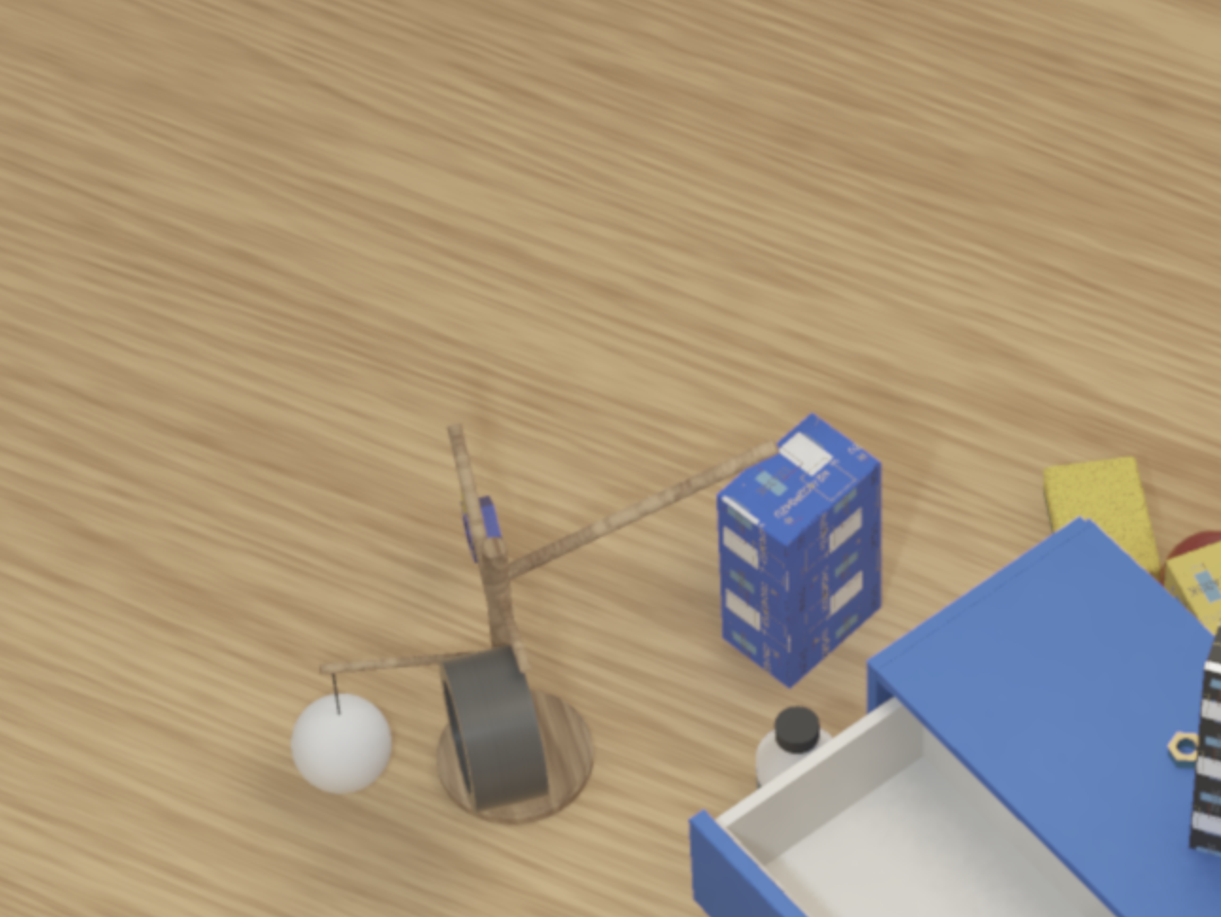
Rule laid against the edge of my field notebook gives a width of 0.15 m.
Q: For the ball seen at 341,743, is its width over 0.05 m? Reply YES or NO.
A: YES
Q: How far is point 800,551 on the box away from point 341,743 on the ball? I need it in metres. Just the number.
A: 0.33
